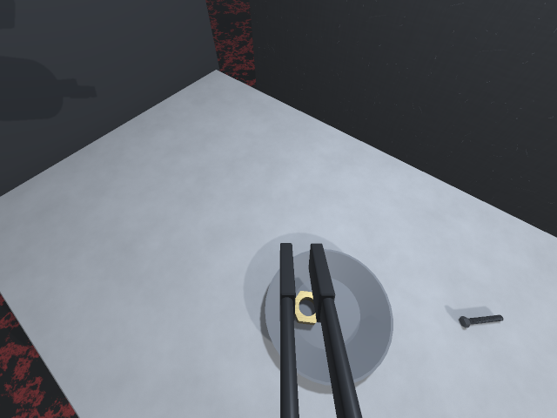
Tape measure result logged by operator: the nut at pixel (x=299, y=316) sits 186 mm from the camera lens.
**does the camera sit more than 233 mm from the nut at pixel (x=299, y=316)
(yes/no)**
No

